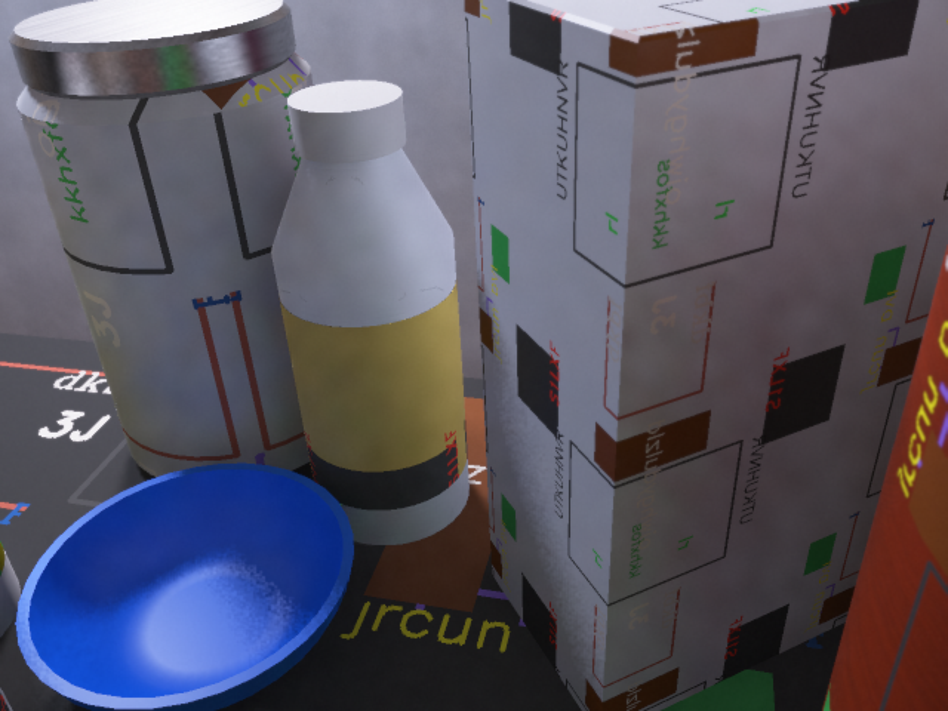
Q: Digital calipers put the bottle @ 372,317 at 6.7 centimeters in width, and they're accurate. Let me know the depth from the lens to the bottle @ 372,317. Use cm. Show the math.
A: Actual size ≈ 6.7 cm, as given
Edge pixels: (284, 327), (456, 297)
Size in pixels = √((456 − 284)² + (327 − 297)²) = 175 px
Focal length ≈ 860 px
Depth = focal length × actual size / size in pixels = 860 × 6.7 / 175 = 32.9 cm
